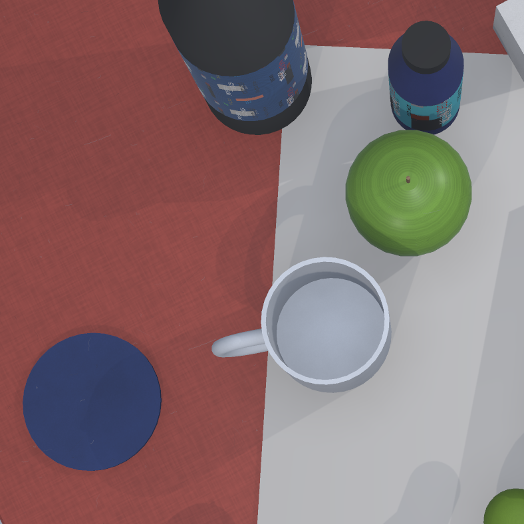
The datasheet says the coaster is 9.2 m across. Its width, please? Roughly 9.2 centimeters. The 9.2 m figure must have the wrong number or unit.
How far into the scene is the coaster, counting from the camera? The camera is 103.7 centimeters from the coaster.
